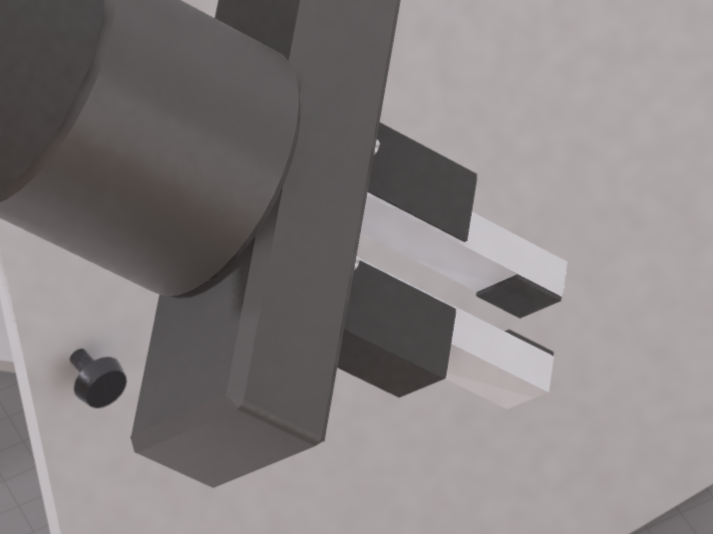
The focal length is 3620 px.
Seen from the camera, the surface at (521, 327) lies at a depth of 2039 mm.
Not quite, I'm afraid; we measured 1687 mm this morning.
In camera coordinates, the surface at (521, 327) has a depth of 1687 mm.
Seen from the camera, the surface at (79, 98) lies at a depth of 716 mm.
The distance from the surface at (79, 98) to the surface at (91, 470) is 859 mm.
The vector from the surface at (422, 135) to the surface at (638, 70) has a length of 120 mm.
